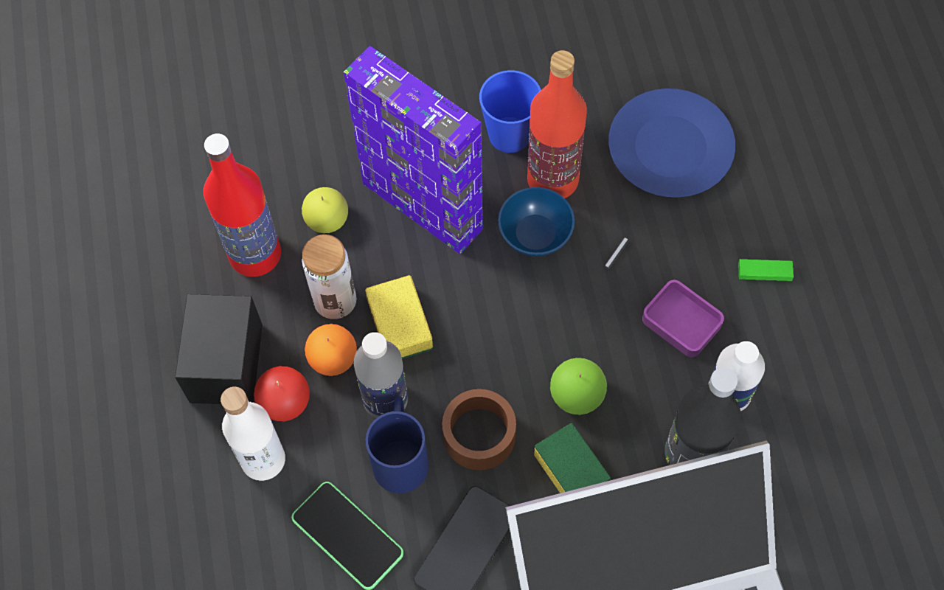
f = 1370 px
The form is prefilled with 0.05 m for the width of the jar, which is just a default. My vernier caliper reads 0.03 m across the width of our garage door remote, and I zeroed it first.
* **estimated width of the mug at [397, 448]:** 0.08 m
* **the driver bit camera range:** 1.96 m
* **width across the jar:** 0.06 m
